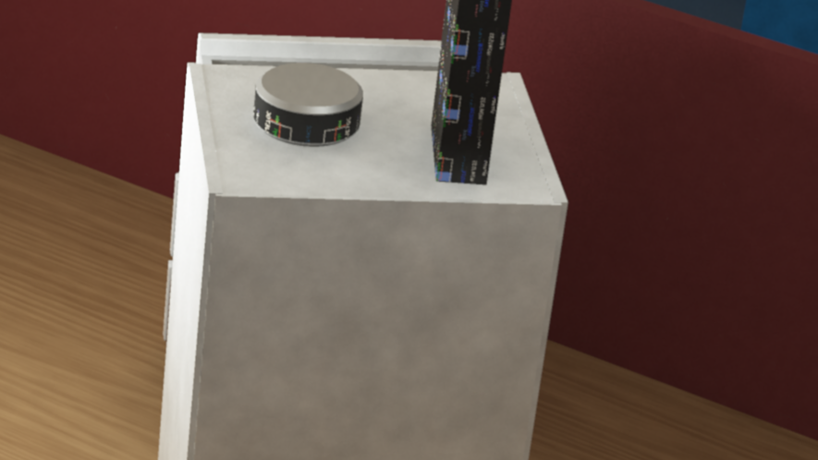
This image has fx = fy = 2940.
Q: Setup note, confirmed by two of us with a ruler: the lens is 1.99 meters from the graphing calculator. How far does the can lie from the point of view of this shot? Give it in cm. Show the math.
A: True size ≈ 8.4 cm
Endpoints: (254, 98), (360, 110)
Size in the image = sqrt((360 - 254)^2 + (110 - 98)^2) = 107 px
Distance from the camera = focal length * true size / size in the image = 2940 * 8.4 / 107 = 230.8 cm
